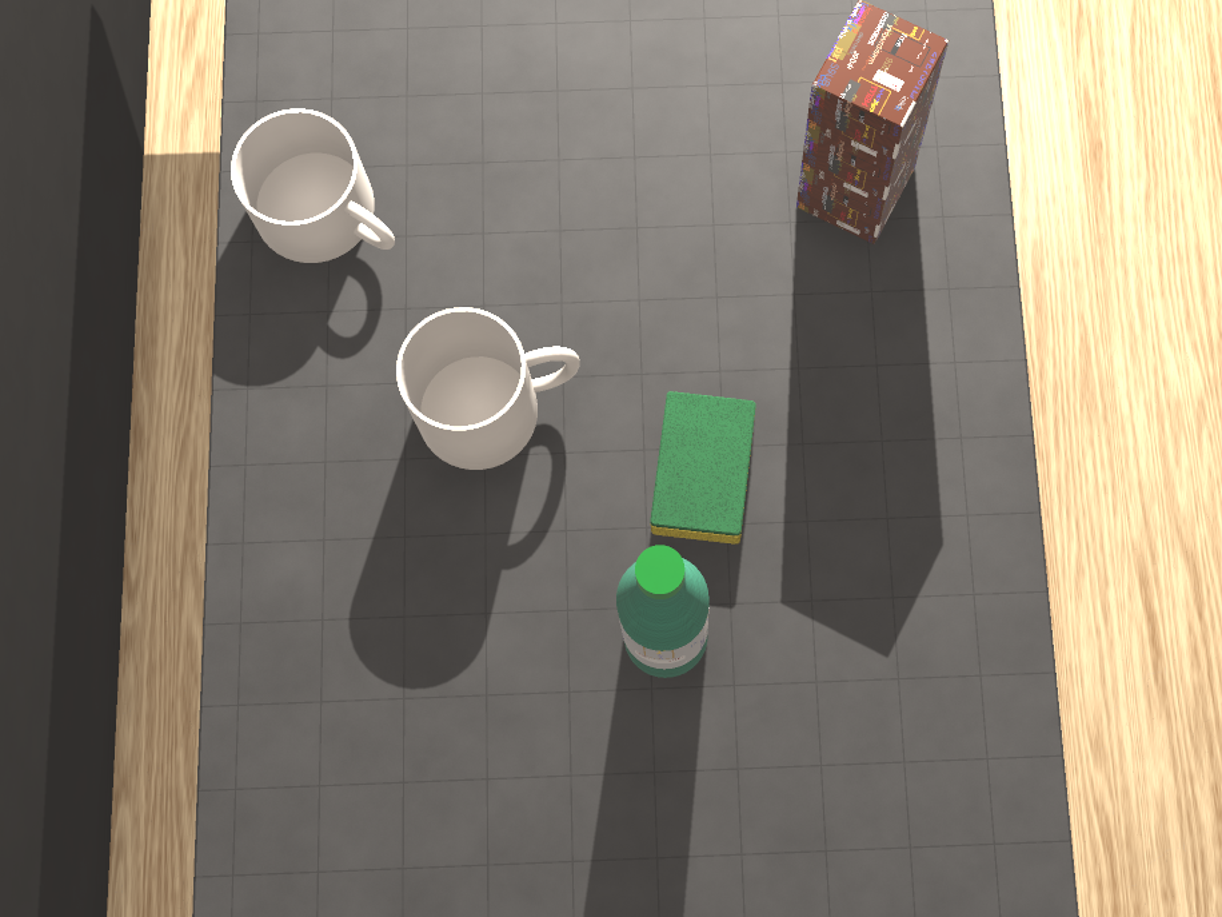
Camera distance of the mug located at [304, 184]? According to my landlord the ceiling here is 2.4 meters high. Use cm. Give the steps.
Physical size ≈ 9.3 cm
Endpoints: (250, 215), (363, 167)
Apparent size = √((363 - 250)² + (215 - 167)²) = 123 px
Focal length ≈ 1940 px
Distance from the camera = focal length × physical size / apparent size = 1940 × 9.3 / 123 = 146.7 cm
